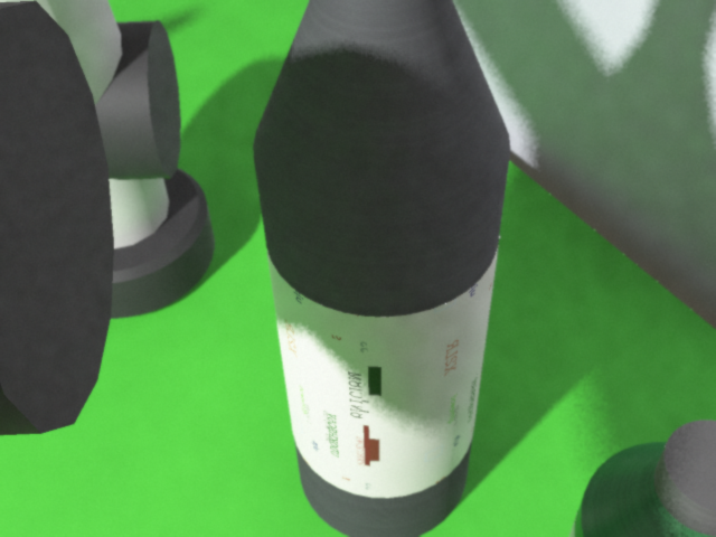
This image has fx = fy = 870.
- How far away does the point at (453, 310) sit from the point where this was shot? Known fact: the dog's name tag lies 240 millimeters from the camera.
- approx. 267 millimeters
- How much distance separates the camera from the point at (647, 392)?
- approx. 418 millimeters
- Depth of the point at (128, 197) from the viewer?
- approx. 425 millimeters
